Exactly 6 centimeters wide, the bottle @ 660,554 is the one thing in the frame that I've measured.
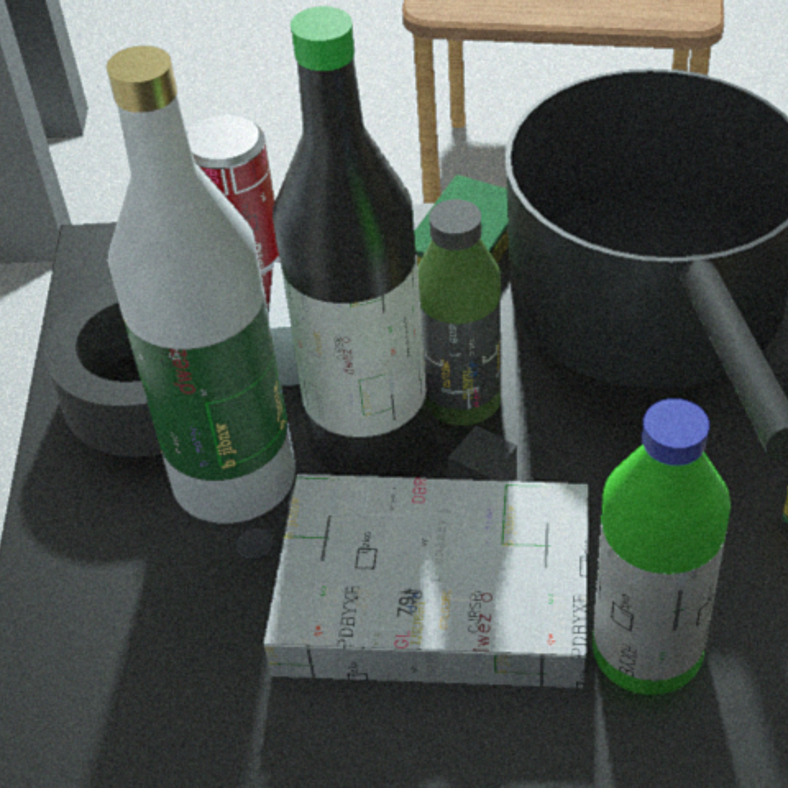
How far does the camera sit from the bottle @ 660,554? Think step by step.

Actual size = 6.0 cm, as given
Endpoints: (601, 536), (721, 557)
Size in the image = sqrt((721 - 601)**2 + (557 - 536)**2) = 122 px
Focal length ~ 1410 px
Depth = focal length * actual size / size in the image = 1410 * 6.0 / 122 = 69.3 cm
